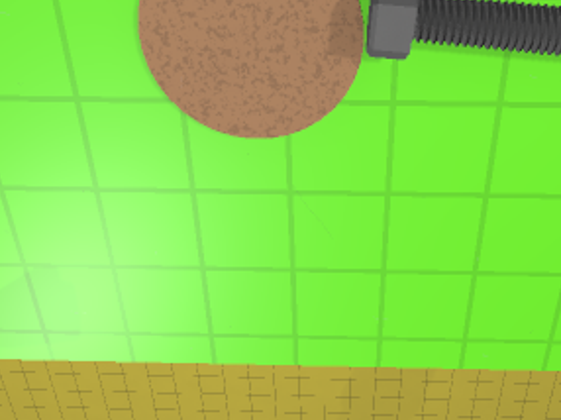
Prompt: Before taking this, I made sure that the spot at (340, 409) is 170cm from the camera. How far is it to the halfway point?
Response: 85cm.

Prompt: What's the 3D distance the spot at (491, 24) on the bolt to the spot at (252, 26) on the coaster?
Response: Around 9.8cm.

